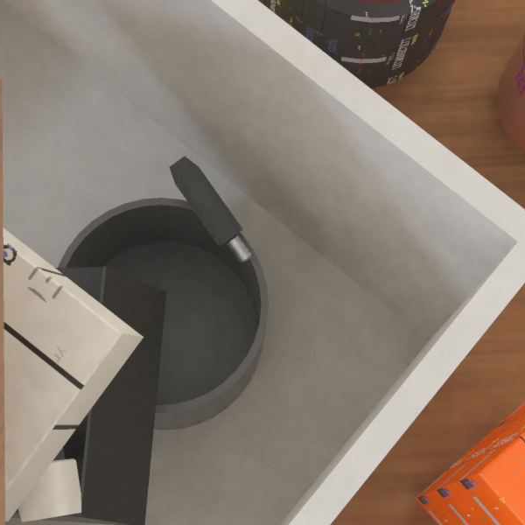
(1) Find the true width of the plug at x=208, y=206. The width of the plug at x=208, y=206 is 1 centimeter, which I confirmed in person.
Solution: 1 centimeter
